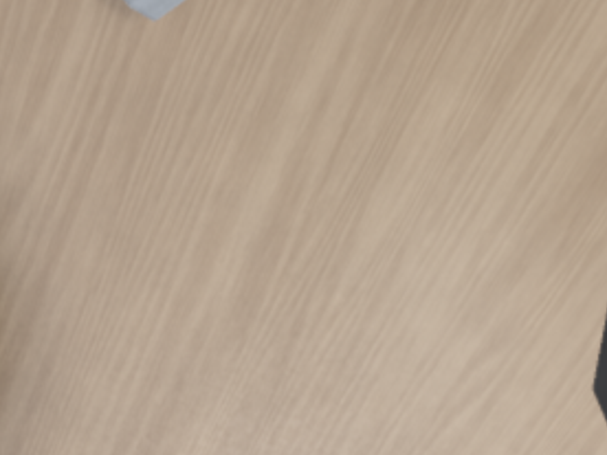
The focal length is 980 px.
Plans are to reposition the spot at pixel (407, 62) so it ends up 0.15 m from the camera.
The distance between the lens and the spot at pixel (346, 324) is 0.279 m.
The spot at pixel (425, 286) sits 0.273 m from the camera.
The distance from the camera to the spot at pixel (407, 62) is 0.236 m.
